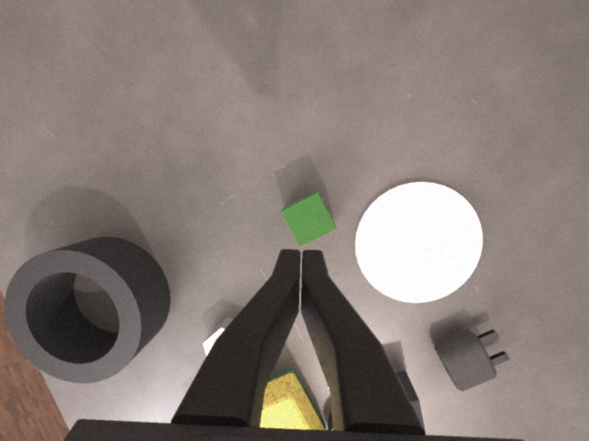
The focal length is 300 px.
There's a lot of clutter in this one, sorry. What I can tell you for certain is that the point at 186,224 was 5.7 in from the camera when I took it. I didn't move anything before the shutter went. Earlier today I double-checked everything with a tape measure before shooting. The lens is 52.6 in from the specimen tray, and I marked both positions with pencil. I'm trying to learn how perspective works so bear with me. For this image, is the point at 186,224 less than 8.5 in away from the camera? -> yep
